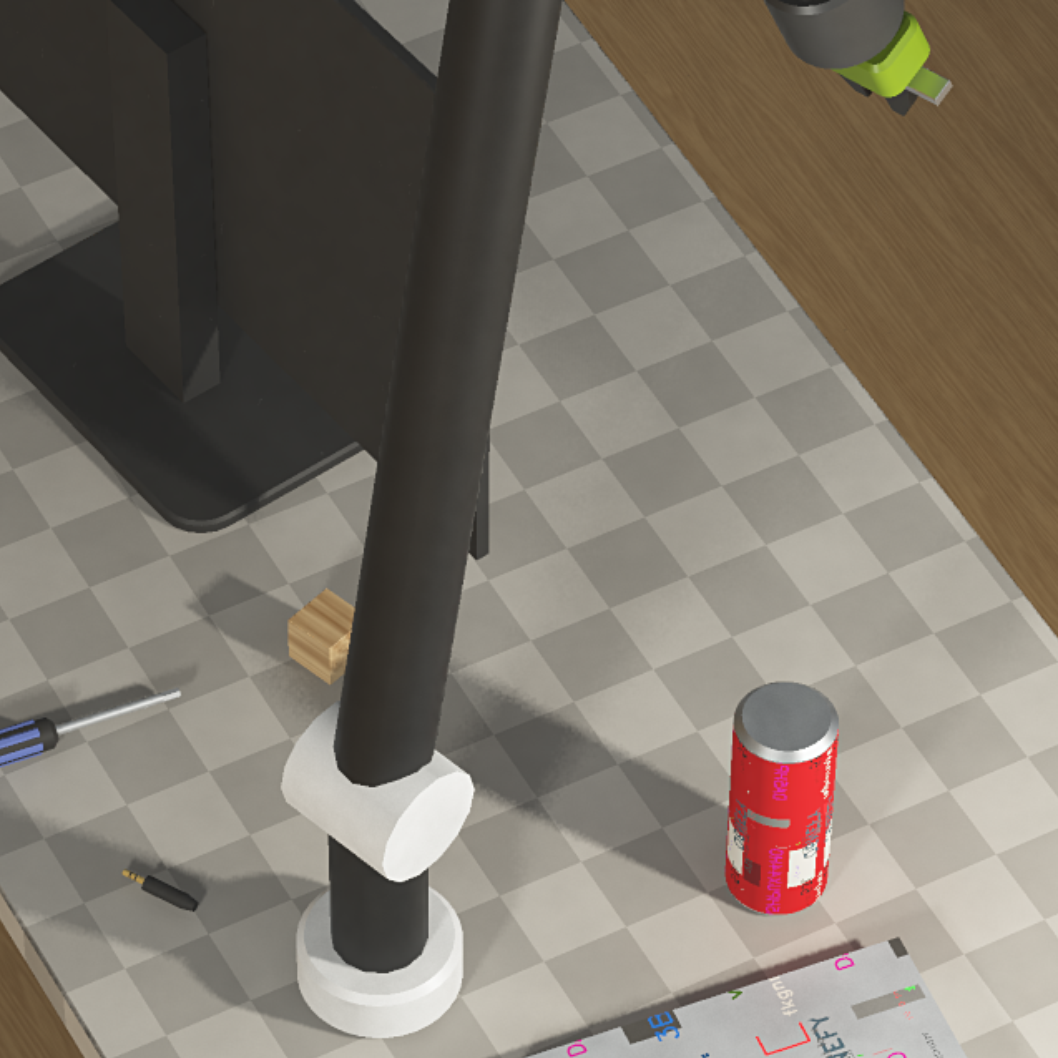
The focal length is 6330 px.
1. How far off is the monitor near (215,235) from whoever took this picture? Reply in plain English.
I'd say 3.42 m.
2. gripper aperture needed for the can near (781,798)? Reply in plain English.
Around 0.05 m across.
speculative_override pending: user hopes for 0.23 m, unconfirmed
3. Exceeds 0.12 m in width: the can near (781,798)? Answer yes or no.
No.
